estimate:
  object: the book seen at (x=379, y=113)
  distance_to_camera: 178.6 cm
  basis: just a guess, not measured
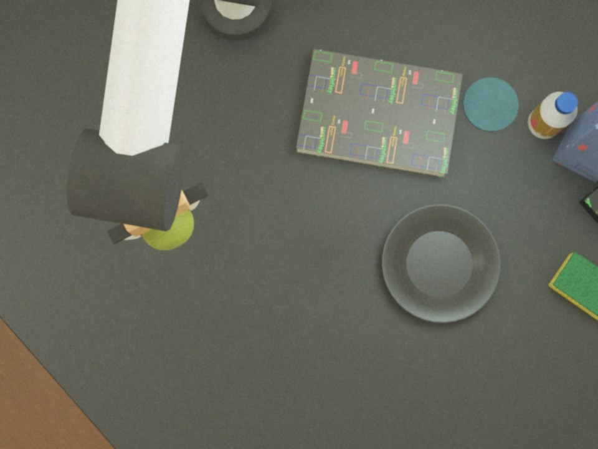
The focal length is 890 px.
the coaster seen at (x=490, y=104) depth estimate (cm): 141
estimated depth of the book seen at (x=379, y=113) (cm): 137.9
